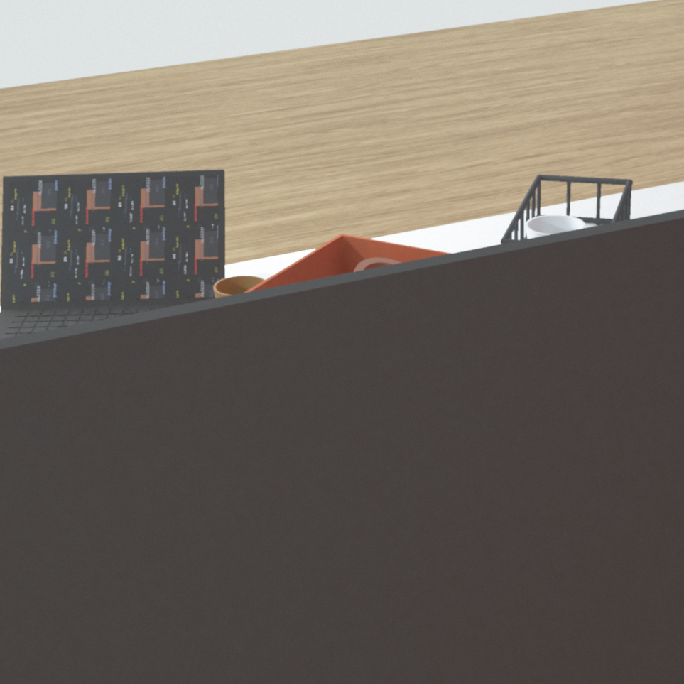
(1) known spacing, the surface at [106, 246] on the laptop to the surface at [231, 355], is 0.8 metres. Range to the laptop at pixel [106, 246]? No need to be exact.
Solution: It's 1.9 metres away.
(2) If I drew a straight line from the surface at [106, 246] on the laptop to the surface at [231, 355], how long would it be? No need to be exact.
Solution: Straight line: 0.8 metres.
